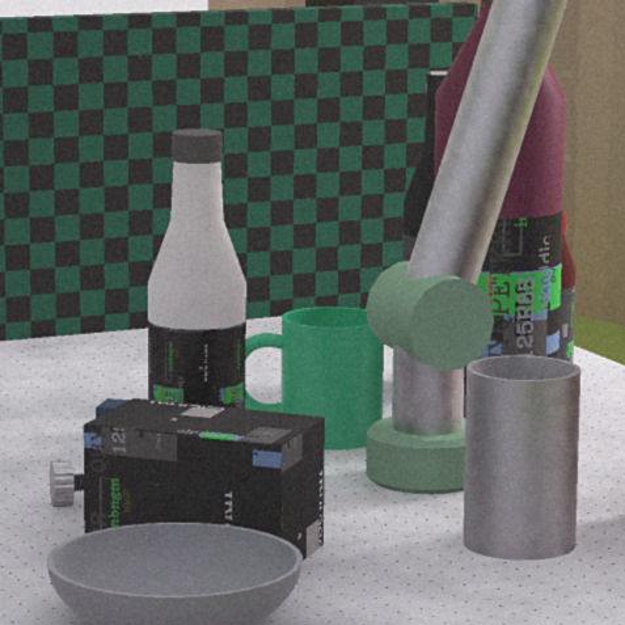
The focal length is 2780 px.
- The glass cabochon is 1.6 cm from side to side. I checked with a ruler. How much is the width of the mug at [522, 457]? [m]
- My estimate is 0.07 meters.
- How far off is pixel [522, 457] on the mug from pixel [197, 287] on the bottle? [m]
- Around 0.23 meters.
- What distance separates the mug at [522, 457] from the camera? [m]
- About 1.61 meters from the camera.
